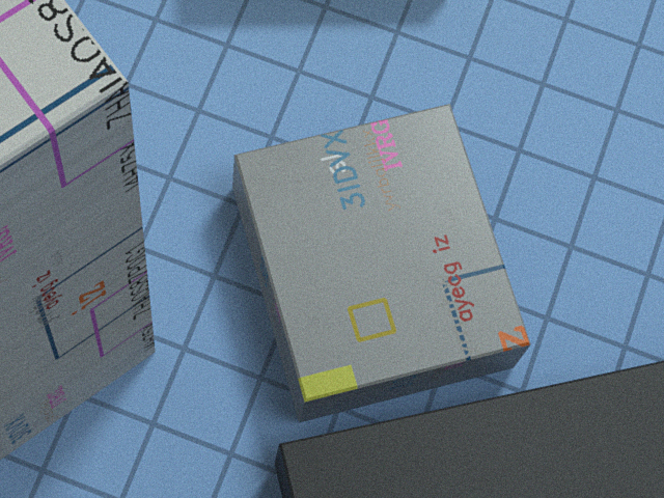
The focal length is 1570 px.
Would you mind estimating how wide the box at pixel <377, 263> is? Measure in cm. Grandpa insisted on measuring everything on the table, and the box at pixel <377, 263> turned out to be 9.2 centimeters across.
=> 9.2 centimeters
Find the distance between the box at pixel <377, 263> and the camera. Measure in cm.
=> 60.4 centimeters
